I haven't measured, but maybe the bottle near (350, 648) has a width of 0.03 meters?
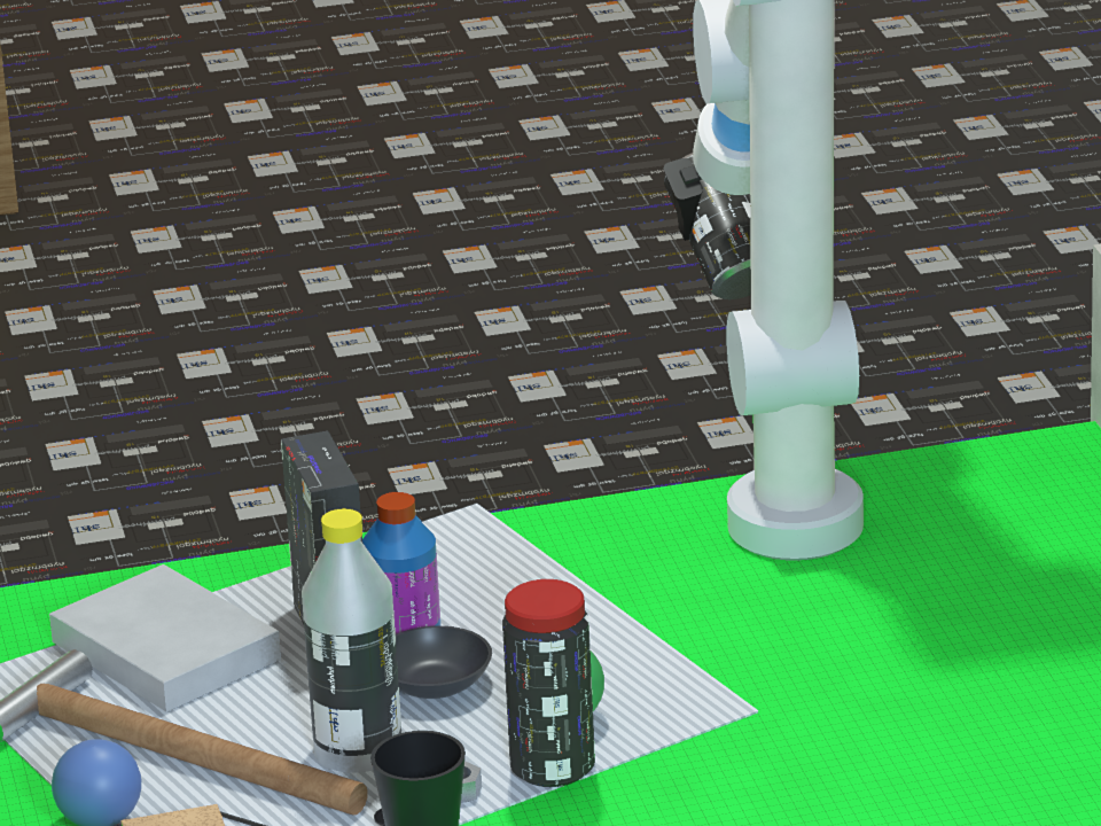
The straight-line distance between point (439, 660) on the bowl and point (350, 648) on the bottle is 0.19 meters.
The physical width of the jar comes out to 0.06 meters.
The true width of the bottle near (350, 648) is 0.07 meters.
